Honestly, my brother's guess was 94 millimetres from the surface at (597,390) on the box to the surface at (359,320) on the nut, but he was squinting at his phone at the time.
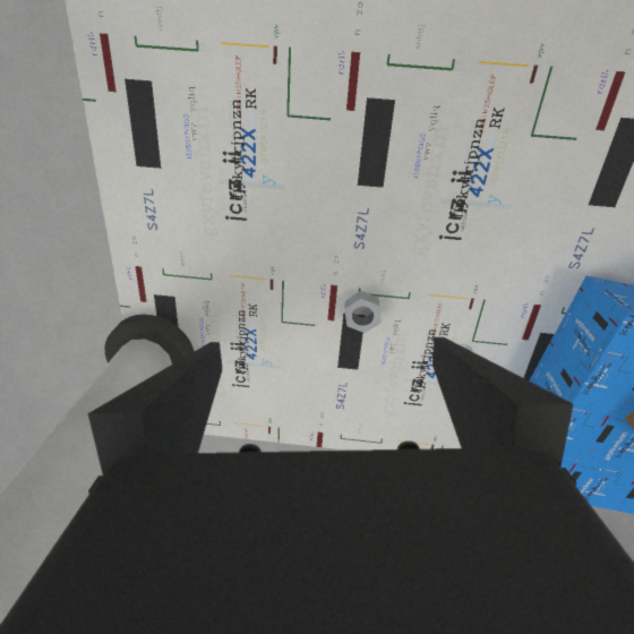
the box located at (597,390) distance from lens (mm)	366
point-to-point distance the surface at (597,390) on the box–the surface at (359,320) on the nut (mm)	208
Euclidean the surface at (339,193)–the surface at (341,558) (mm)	341
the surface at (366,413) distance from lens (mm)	494
